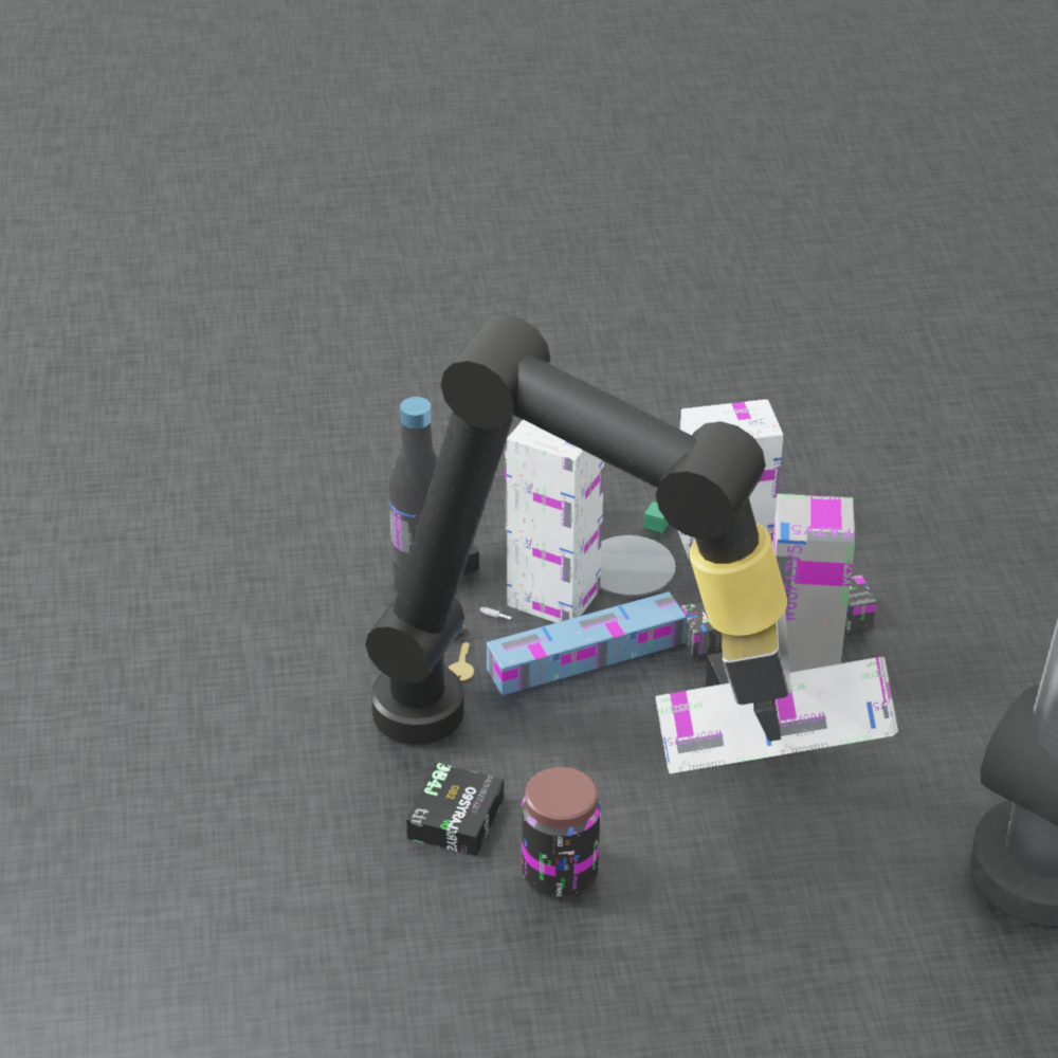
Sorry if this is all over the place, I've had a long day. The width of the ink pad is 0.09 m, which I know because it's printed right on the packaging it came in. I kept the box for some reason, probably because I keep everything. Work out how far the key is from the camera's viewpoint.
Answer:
Depth: 2.44 m.
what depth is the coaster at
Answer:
It's 2.56 m away.
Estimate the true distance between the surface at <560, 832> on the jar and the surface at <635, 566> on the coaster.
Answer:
Roughly 0.47 m.
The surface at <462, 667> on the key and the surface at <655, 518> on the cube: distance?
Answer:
Looks like 0.3 m.
